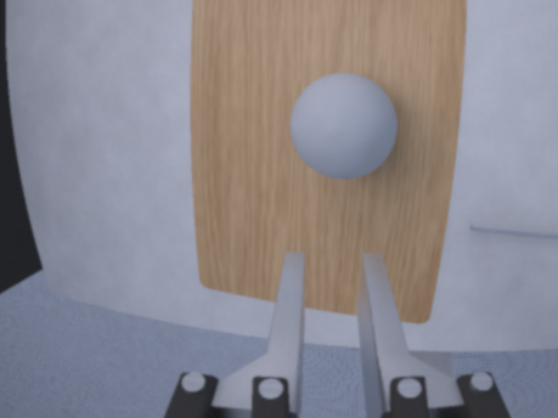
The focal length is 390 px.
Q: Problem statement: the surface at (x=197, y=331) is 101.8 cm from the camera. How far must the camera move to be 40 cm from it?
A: 61.8 cm
